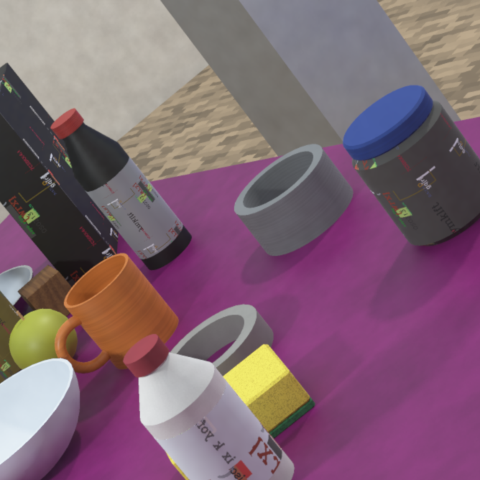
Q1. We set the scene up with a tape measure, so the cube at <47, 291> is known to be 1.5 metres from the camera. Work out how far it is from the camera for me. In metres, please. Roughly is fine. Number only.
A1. 1.5

